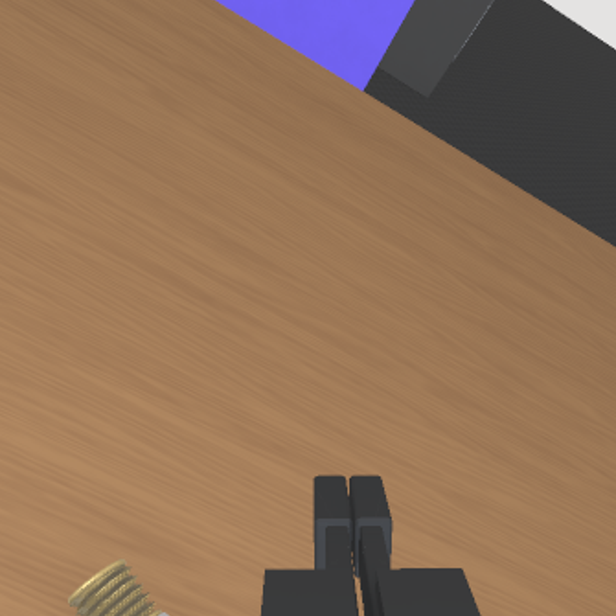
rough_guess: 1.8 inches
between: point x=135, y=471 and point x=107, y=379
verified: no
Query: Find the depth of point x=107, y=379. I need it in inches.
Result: 12.8 inches
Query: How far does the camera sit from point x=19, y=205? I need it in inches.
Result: 14.6 inches
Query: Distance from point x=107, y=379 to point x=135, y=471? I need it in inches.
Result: 2 inches
